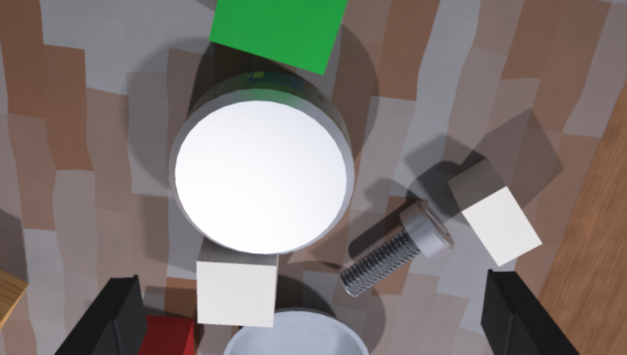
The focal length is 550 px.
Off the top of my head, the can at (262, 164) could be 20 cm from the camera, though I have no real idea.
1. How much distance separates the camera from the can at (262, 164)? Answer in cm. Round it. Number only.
24
